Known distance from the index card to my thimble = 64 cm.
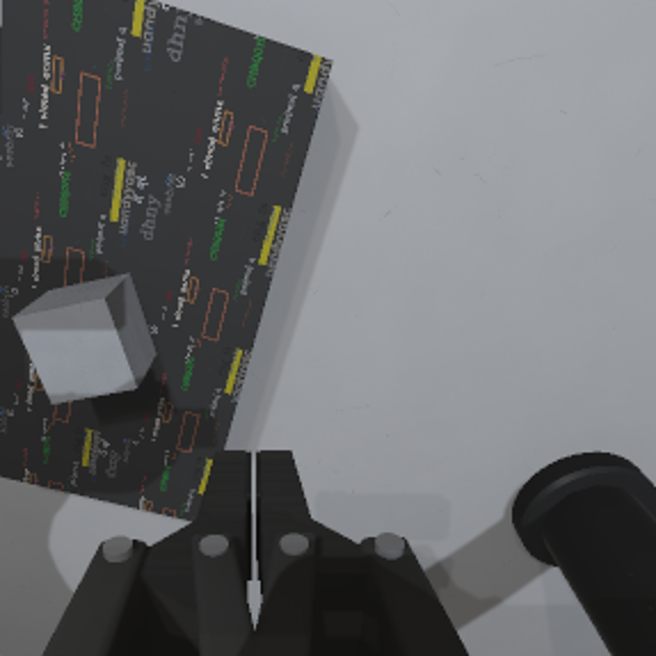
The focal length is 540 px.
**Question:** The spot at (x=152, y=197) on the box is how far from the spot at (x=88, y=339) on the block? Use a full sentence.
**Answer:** Going straight from the spot at (x=88, y=339) on the block to the spot at (x=152, y=197) on the box covers 7.1 cm.

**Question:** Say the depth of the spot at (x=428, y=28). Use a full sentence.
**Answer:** The depth of the spot at (x=428, y=28) is 29.1 cm.

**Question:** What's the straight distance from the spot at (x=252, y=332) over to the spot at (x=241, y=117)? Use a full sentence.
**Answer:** Between the spot at (x=252, y=332) and the spot at (x=241, y=117), the distance is 9.3 cm.

